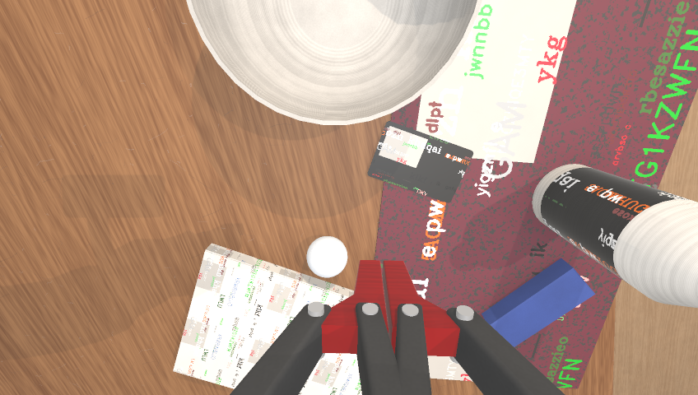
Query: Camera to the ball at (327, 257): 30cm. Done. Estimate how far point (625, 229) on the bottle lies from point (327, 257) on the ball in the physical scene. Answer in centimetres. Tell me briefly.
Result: 22.3cm
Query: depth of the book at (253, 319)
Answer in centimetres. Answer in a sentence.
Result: That's 34.7cm.
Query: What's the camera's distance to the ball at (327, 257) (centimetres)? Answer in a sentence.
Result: It's 30cm away.
